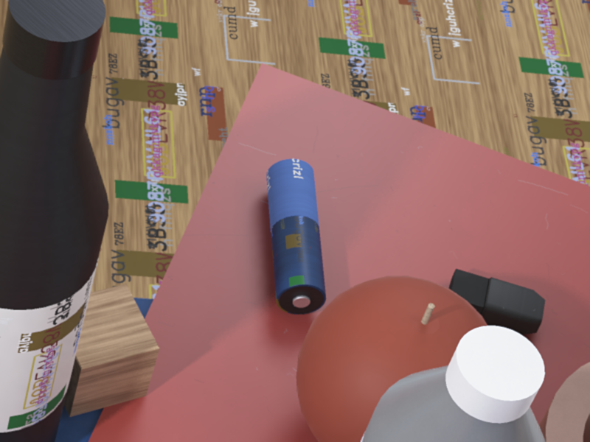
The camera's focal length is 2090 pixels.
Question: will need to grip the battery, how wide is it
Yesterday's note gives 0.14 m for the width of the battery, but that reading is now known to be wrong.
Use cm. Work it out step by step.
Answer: Distance ≈ 88.8 cm
Endpoints: (271, 238), (319, 234)
Size in the image = √((319 − 271)² + (238 − 234)²) = 48 px
Real size = distance × size in the image / focal length = 88.8 × 48 / 2090 = 2.0 cm
